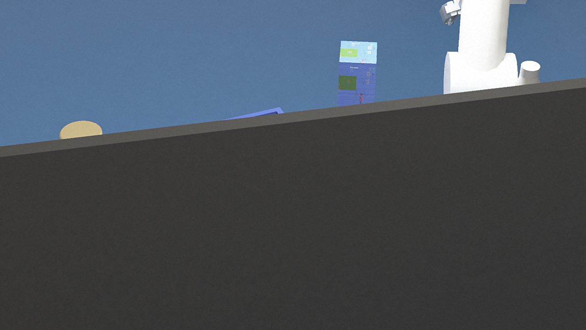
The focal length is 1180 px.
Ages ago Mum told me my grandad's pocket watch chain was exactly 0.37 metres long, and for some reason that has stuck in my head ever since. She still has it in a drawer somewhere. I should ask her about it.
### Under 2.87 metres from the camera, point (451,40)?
no

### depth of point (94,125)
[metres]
2.09 metres

